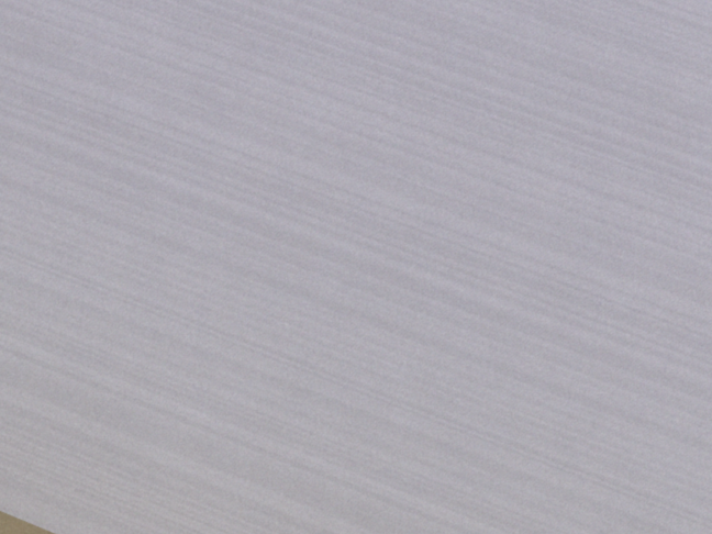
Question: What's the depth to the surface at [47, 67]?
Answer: Approximately 96.9 cm

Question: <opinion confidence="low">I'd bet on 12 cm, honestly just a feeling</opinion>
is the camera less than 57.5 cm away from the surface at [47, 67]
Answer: No

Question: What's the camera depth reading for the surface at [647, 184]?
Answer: Approximately 90.4 cm

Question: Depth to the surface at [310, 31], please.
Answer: Approximately 93.5 cm

